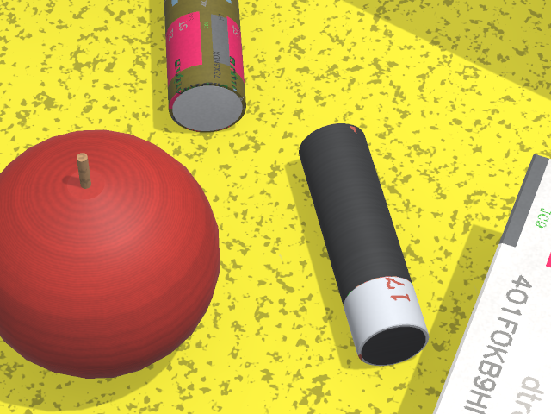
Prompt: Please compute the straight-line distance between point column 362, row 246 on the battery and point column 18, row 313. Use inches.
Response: 4

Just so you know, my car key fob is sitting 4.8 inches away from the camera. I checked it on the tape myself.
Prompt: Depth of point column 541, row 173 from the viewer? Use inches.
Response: 18

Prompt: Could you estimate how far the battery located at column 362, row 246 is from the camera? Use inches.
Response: 18

